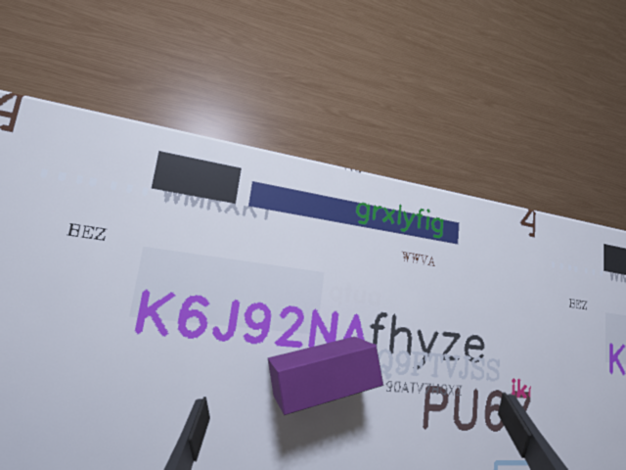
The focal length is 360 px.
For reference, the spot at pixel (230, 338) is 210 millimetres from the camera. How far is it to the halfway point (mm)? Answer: 105 millimetres
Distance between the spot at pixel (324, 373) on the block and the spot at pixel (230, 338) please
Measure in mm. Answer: 60 millimetres
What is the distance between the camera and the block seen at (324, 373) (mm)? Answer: 189 millimetres
